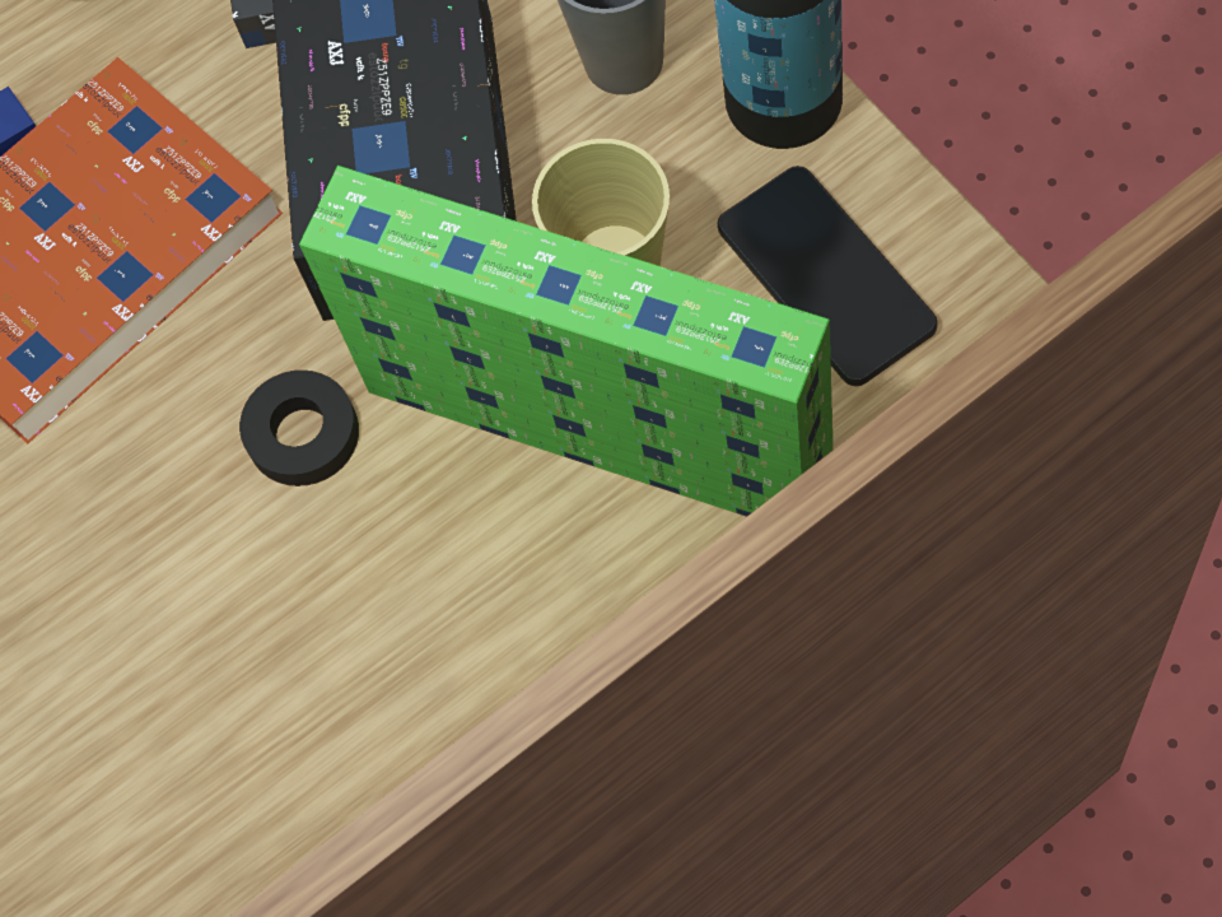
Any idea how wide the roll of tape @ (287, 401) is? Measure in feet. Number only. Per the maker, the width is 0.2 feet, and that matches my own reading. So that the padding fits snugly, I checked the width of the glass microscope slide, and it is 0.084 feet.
0.2
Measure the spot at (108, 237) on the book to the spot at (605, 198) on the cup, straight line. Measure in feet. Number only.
0.9
